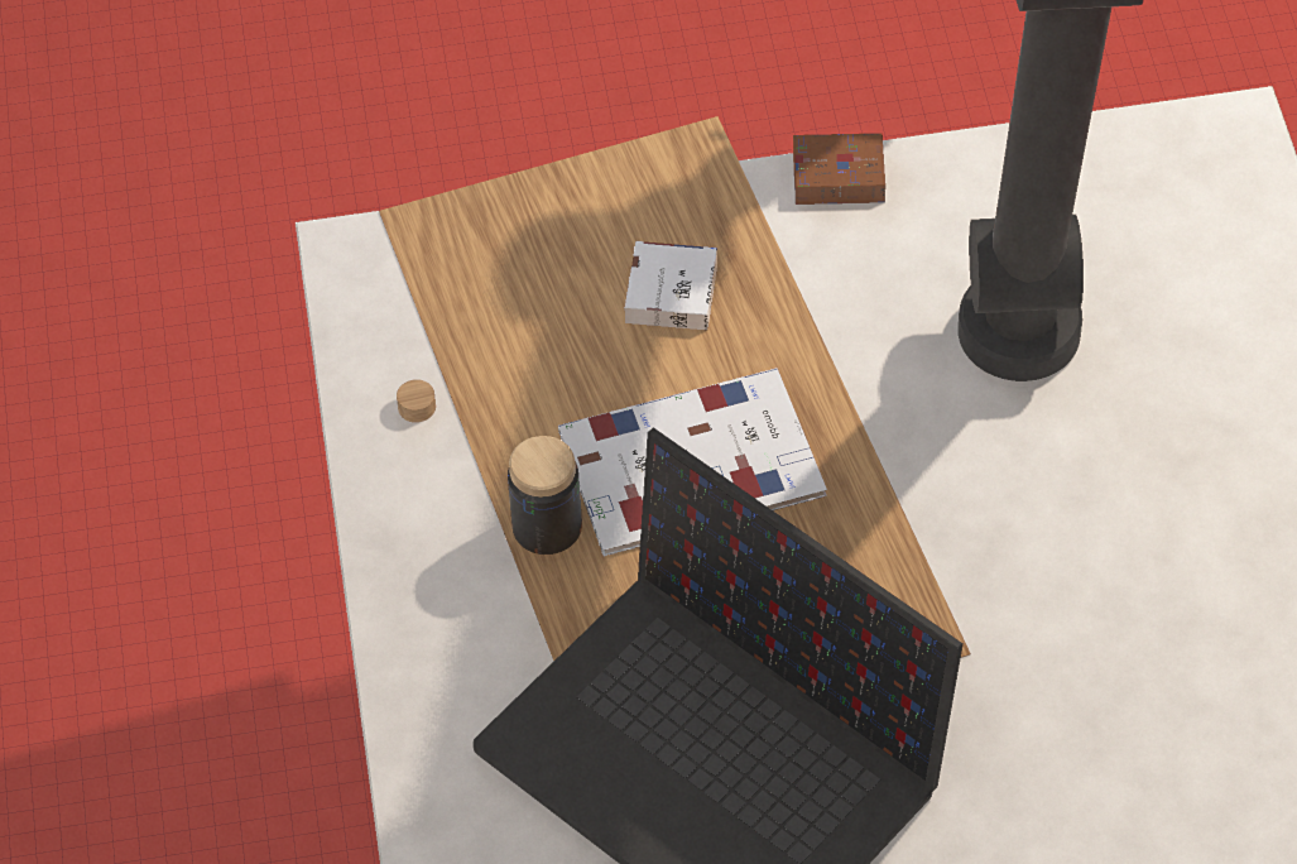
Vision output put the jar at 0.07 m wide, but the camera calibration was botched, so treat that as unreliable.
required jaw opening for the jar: 0.06 m
